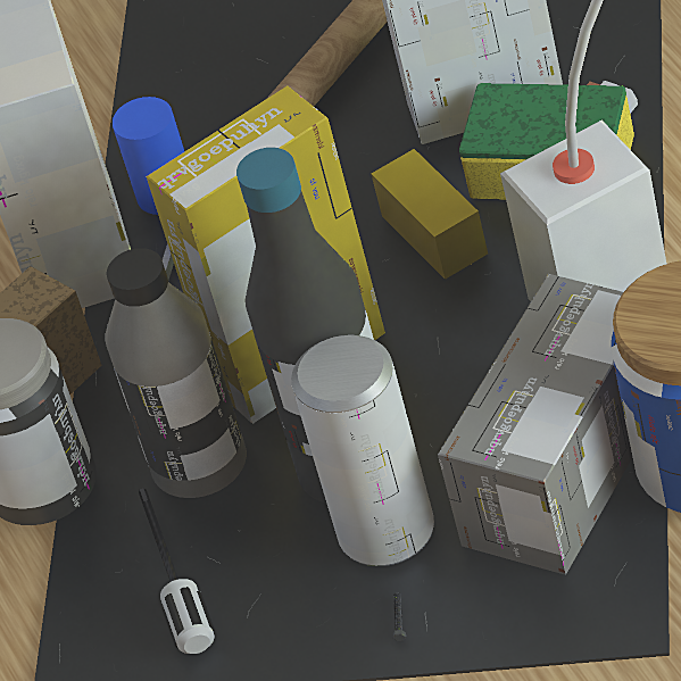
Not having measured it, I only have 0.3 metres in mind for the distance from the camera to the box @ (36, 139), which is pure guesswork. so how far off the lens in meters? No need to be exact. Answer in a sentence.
The camera depth at the box @ (36, 139) is 2 metres.

